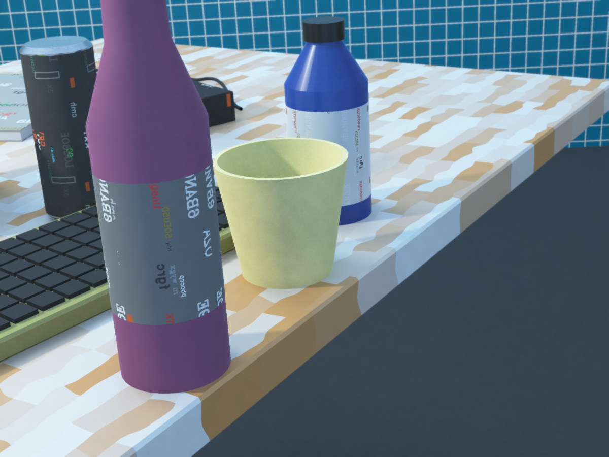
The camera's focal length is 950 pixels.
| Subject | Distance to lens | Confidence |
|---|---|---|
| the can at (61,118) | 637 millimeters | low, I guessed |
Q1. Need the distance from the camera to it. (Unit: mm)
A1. 695

